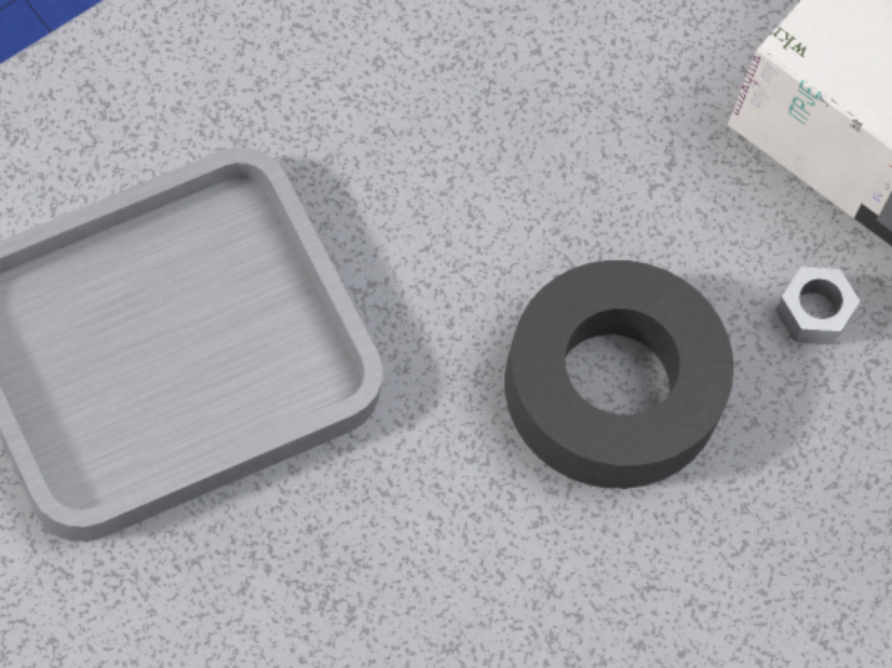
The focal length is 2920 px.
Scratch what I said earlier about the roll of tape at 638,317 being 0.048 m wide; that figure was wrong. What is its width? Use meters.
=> Approx. 0.061 m
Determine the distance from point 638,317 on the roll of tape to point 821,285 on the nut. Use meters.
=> Approx. 0.057 m
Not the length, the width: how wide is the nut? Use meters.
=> Approx. 0.019 m
